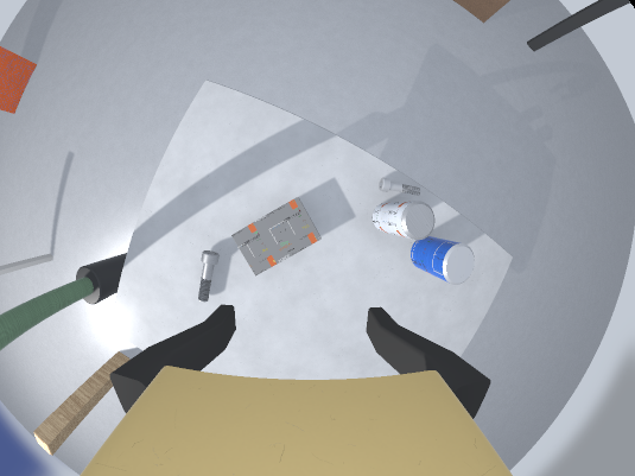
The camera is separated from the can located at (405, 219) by 31.9 centimetres.
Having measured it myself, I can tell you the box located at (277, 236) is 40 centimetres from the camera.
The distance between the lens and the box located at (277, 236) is 40 centimetres.
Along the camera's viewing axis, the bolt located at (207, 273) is 40.8 centimetres out.
